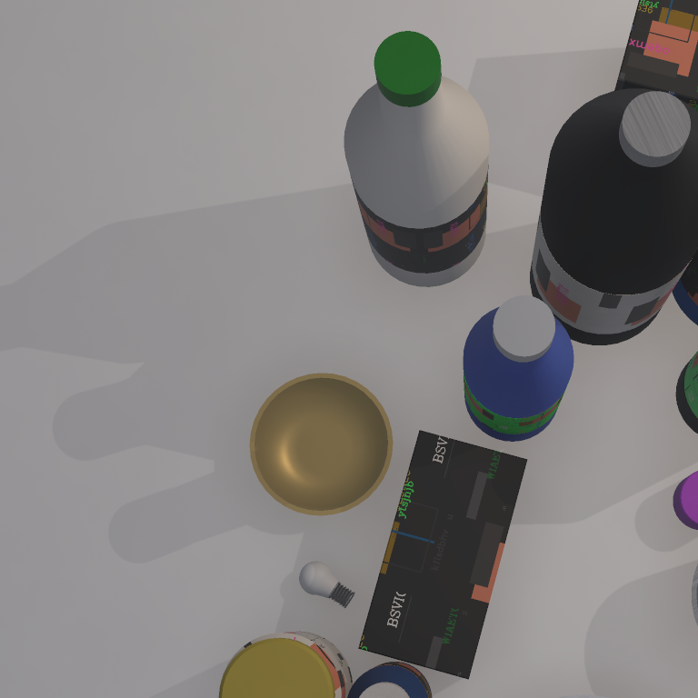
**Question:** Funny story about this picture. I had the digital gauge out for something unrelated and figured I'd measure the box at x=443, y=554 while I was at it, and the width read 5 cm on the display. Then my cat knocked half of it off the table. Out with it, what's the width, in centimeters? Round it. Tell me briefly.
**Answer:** 5 cm

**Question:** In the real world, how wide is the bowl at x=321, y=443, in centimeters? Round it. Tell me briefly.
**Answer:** 7 cm

